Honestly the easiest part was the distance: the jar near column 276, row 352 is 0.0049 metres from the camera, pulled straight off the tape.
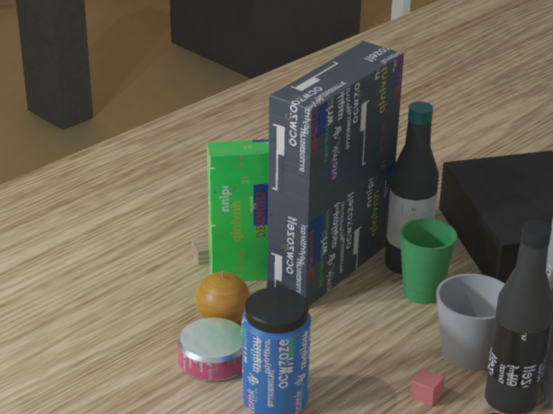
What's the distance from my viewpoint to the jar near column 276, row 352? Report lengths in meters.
It looks closer to 1.33 metres, so I'd double-check that 0.0049 metres.
